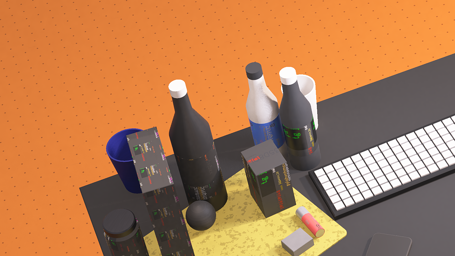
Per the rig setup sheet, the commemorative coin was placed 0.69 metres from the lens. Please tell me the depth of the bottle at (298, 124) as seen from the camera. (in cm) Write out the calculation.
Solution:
Real size ≈ 5.9 cm
Endpoints: (281, 122), (312, 115)
Size in pixels = √((312 − 281)² + (122 − 115)²) = 32 px
Focal length ≈ 1660 px
Distance from the camera = focal length × real size ÷ size in pixels = 1660 × 5.9 ÷ 32 = 306.1 cm
